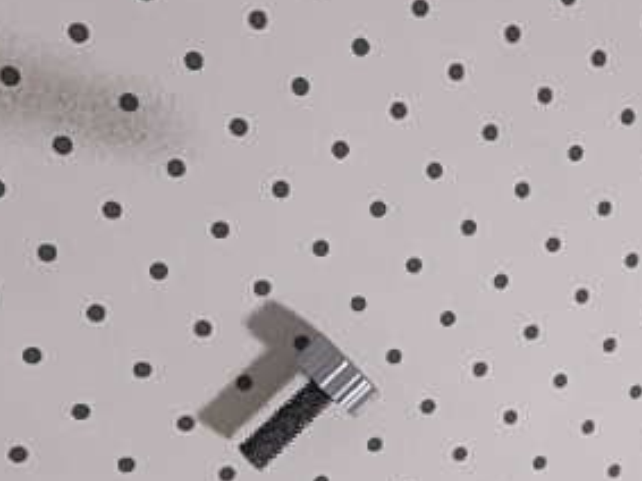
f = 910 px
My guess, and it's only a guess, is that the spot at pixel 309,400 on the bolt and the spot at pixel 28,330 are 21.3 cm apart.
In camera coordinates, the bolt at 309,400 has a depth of 19.9 cm.
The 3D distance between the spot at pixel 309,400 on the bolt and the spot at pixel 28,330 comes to 6 cm.
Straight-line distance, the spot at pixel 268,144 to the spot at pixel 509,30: 6 cm.
